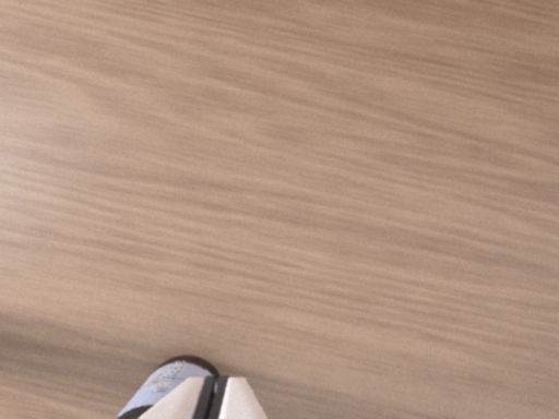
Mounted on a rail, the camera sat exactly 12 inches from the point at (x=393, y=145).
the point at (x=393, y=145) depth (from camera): 12 inches.
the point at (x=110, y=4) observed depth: 12 inches.
